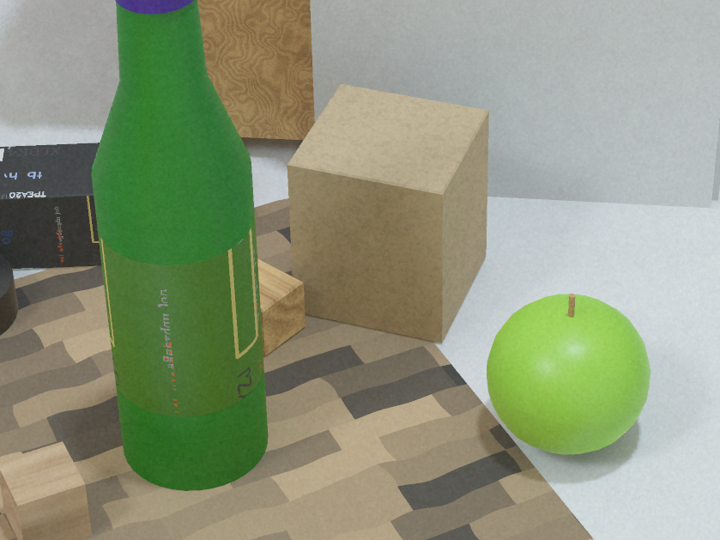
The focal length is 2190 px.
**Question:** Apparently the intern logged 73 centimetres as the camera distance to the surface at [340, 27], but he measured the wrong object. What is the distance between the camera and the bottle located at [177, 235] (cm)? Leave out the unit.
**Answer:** 80.5

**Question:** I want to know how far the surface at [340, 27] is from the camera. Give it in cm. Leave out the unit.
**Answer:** 99

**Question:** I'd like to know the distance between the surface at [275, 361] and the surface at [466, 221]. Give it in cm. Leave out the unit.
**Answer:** 10.2

